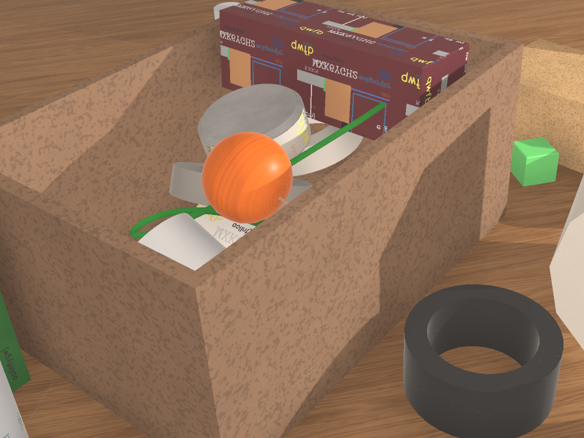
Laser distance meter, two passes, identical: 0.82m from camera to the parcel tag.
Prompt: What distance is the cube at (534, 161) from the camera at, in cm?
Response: 77.4

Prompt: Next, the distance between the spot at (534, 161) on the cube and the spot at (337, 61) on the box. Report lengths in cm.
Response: 24.9

